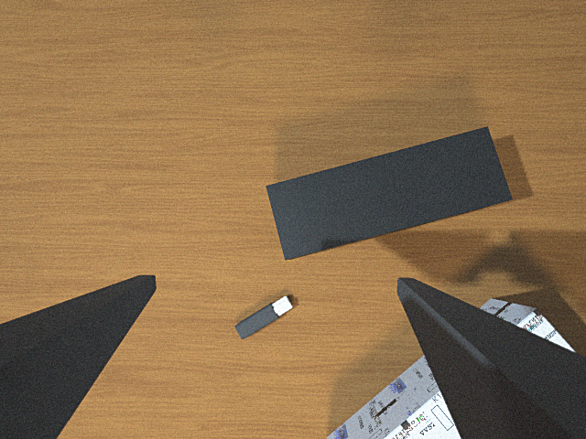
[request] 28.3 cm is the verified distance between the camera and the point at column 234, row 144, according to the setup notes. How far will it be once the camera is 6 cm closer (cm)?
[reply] 22.3 cm
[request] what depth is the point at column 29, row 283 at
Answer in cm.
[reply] approx. 27.8 cm
